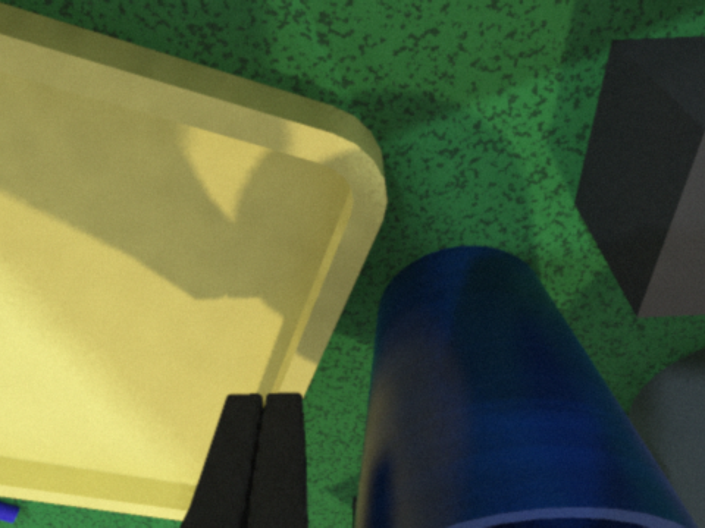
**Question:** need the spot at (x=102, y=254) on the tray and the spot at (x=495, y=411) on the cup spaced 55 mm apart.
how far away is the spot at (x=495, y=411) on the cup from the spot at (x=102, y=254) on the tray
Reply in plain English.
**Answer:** The distance from the spot at (x=102, y=254) on the tray to the spot at (x=495, y=411) on the cup is 103 mm.

